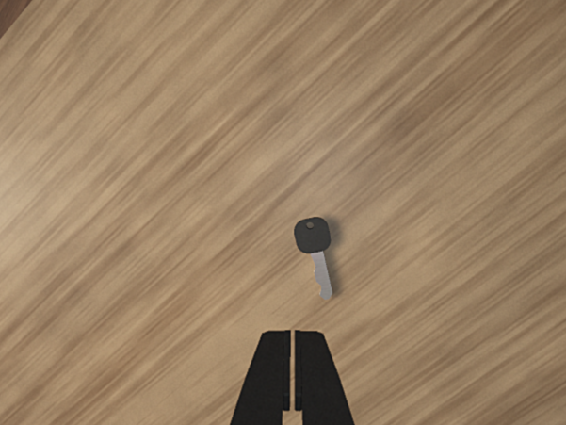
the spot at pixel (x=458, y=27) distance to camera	174 millimetres
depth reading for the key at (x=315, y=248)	196 millimetres
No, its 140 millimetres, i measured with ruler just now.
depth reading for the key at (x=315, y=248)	140 millimetres
